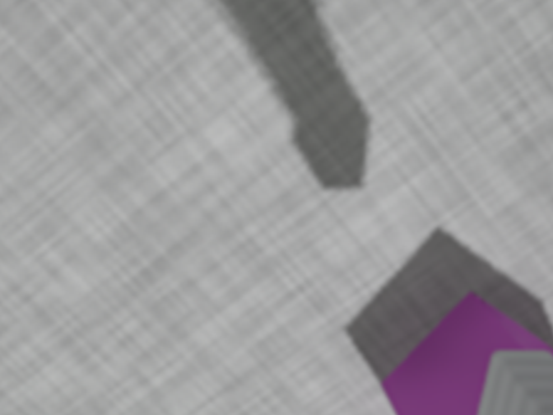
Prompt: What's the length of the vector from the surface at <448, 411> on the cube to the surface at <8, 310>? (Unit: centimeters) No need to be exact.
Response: About 9 cm.

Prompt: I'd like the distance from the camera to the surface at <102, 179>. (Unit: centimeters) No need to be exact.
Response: About 12 cm.

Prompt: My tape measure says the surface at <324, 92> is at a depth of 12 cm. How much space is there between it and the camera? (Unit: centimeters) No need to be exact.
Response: 12 cm.

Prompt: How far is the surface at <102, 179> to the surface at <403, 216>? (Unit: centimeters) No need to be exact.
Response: About 6 cm.

